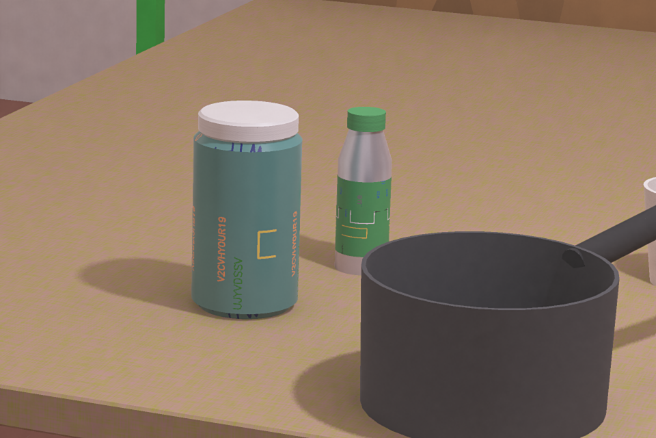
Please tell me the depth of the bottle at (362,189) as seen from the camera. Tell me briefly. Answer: Looks like 1.76 m.
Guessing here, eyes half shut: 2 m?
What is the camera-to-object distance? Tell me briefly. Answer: Around 1.76 m.
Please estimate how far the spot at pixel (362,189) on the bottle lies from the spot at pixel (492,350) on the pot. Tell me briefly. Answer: approx 0.36 m
